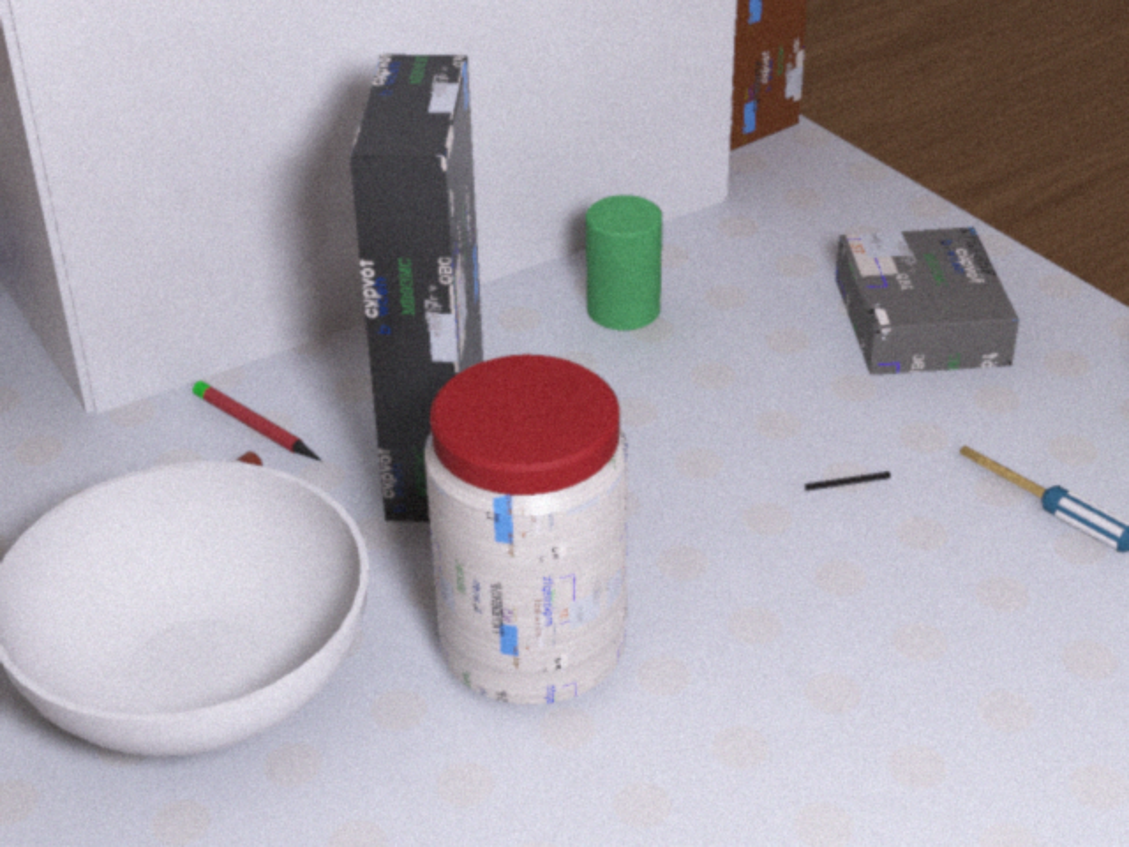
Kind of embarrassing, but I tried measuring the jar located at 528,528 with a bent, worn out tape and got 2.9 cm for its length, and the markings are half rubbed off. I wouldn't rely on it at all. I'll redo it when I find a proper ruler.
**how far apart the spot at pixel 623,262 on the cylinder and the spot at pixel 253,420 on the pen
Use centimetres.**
19.5

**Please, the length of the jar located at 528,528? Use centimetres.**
13.7

